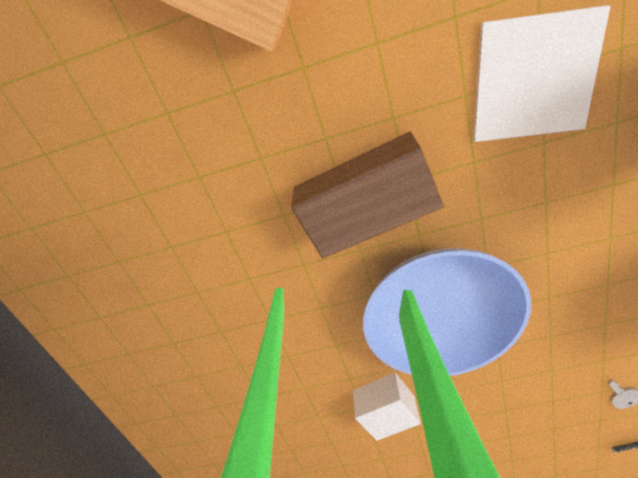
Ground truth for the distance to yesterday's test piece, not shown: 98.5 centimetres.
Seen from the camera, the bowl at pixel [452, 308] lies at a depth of 31.1 centimetres.
